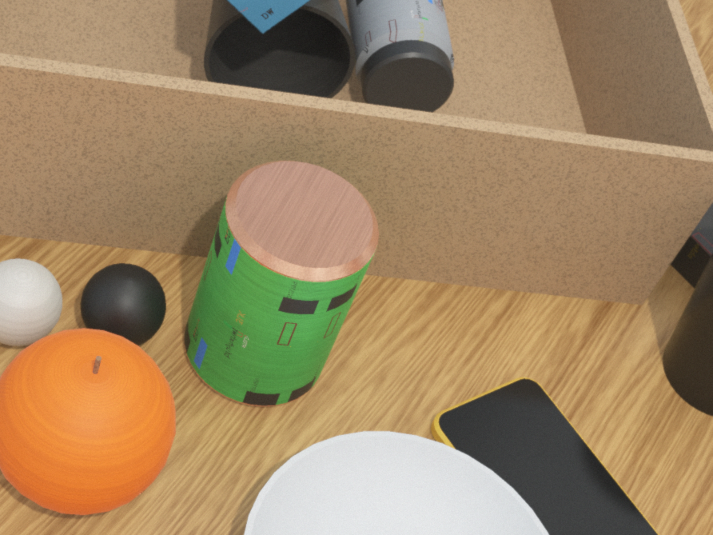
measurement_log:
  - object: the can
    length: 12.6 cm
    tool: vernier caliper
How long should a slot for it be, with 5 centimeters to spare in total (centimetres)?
17.6 centimeters
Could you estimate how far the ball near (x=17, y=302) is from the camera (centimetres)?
Around 70.2 centimeters
